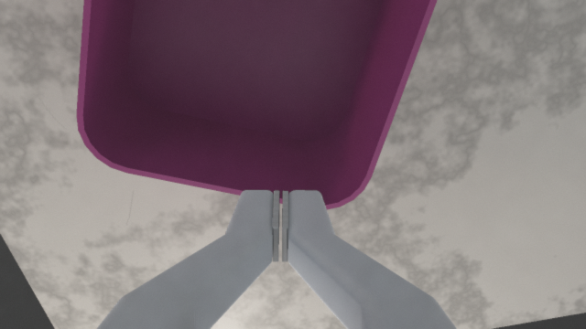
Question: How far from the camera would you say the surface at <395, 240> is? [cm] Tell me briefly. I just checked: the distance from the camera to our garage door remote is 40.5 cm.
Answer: Depth: 31.2 cm.

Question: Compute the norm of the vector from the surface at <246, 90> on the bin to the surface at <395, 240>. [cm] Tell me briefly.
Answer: Roughly 13.4 cm.

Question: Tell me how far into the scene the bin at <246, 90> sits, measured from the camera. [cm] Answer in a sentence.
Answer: I'd say 26 cm.

